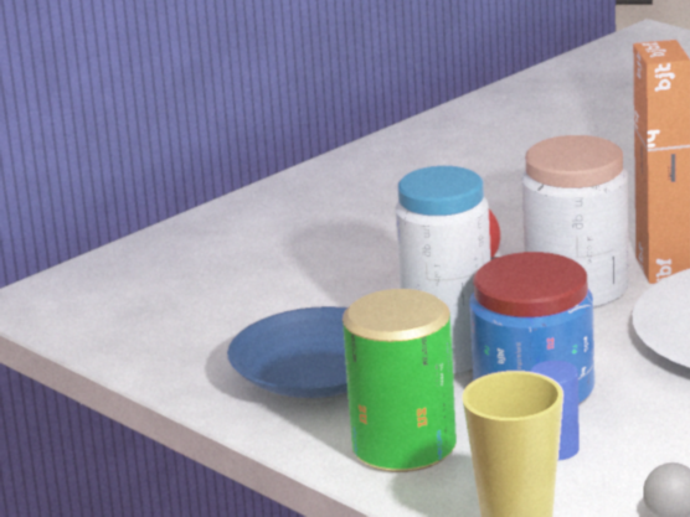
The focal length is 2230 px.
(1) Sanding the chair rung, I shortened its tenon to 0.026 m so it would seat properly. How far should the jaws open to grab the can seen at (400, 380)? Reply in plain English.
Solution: 0.07 m
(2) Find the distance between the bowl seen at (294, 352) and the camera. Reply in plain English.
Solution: Somewhere near 1.71 m.
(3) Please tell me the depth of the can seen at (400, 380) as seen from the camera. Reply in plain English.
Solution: Close to 1.51 m.
